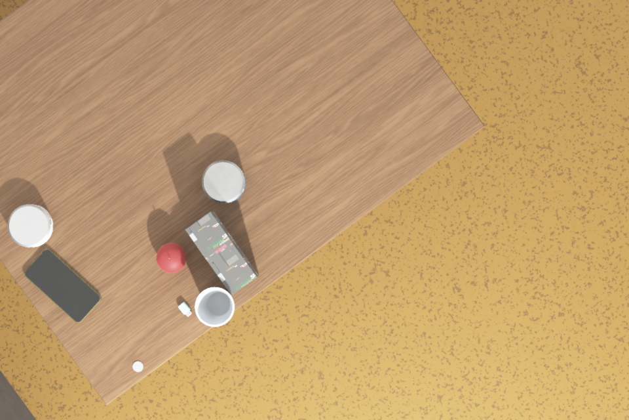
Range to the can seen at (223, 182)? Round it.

2.6m

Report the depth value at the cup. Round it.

2.6m

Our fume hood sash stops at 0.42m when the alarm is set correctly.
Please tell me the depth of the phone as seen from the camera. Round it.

2.6m

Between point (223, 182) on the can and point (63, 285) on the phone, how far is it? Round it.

0.4m

